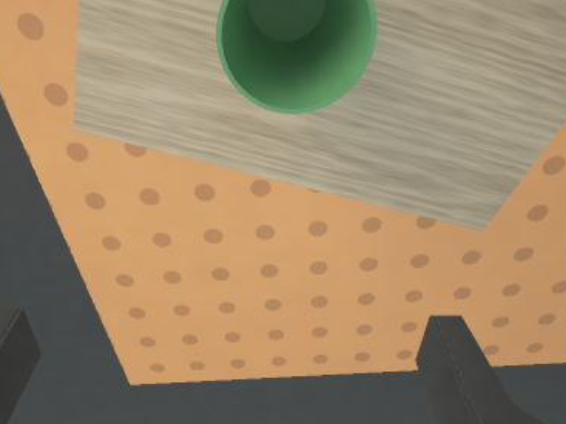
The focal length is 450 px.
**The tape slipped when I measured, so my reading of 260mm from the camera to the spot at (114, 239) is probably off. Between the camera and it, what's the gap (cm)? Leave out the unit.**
44.9

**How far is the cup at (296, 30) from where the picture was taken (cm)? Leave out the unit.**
33.7

